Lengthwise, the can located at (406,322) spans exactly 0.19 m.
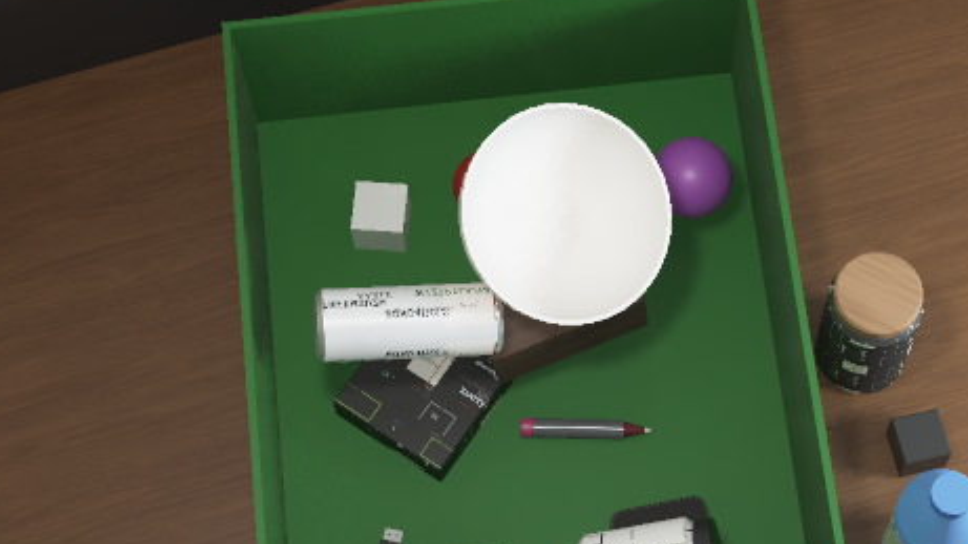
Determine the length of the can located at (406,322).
Based on your figure, 0.19 m.
